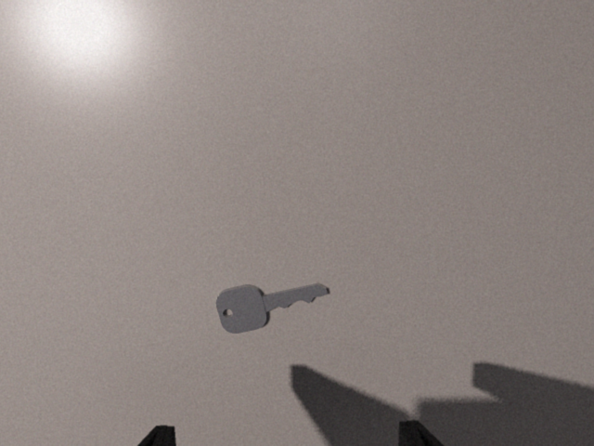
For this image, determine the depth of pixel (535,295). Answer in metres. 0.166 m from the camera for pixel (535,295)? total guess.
Pixel (535,295) sits about 0.23 m away.
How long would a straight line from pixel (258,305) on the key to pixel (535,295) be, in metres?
That's roughly 0.111 m.
